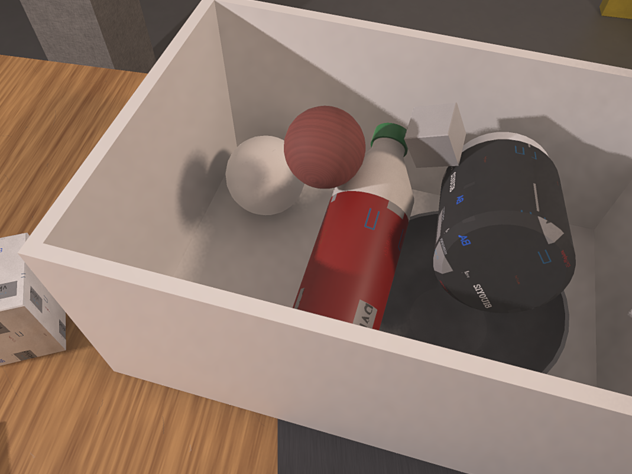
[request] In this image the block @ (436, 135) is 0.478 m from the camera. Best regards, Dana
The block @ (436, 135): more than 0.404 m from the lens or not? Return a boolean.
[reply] True
